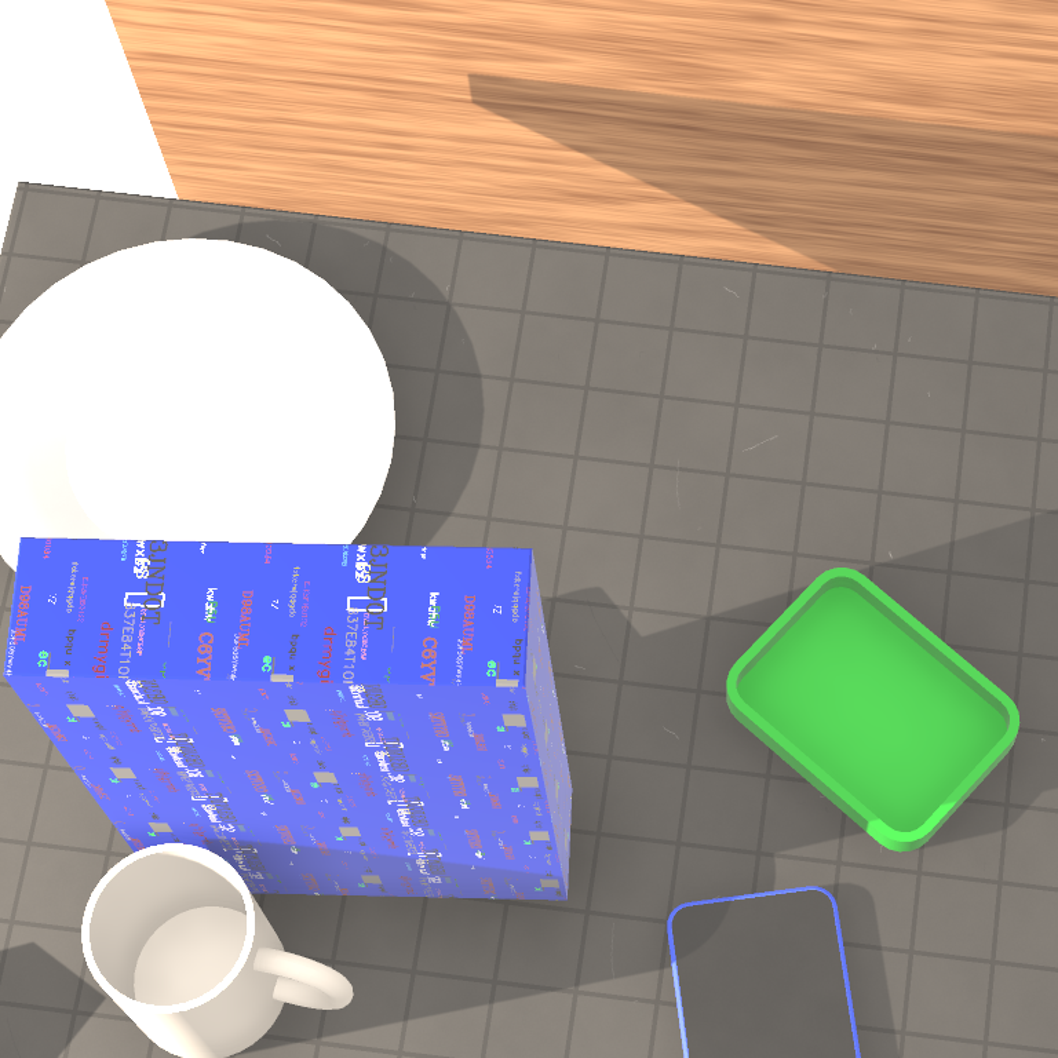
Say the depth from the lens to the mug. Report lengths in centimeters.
Approximately 121 cm.
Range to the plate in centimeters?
Approximately 131 cm.
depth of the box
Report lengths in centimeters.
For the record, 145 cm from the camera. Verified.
145 cm.
